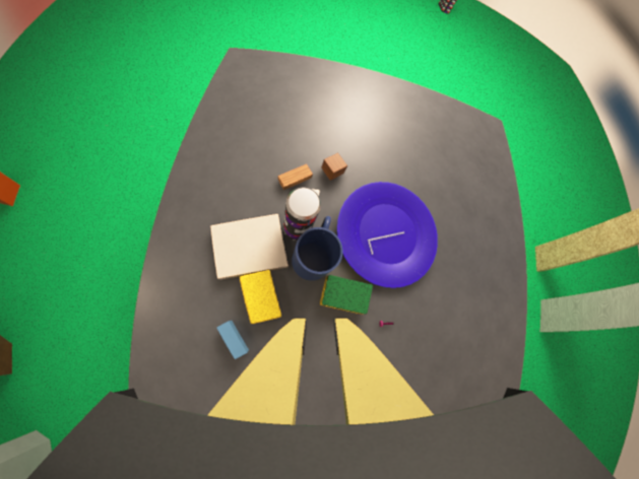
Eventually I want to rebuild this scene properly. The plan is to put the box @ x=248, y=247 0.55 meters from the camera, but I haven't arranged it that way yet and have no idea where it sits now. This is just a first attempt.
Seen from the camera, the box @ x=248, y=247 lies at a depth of 0.48 meters.
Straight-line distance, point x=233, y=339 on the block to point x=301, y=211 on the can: 0.25 meters.
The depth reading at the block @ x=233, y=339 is 0.43 meters.
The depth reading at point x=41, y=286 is 0.86 meters.
